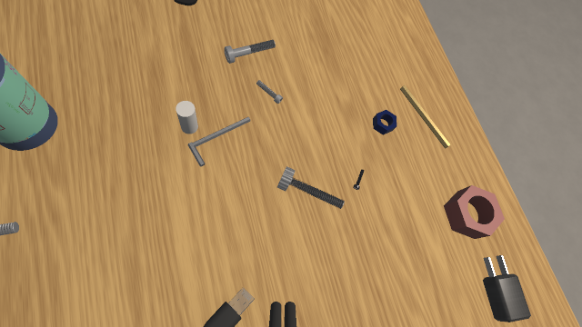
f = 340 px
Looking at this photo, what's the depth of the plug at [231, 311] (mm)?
235 millimeters.

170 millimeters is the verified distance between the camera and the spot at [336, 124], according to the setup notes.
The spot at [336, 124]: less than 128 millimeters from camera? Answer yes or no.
No.

